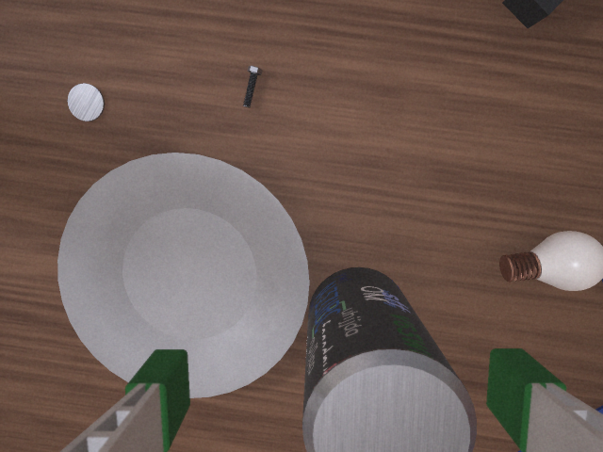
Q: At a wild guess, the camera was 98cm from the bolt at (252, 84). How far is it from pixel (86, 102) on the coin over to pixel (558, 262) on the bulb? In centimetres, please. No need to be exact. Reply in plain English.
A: Estimated: 30cm.
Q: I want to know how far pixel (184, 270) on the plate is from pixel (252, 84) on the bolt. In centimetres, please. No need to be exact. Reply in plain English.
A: Somewhere around 13cm.
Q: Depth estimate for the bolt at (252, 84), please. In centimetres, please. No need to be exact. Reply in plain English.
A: It's about 24cm away.
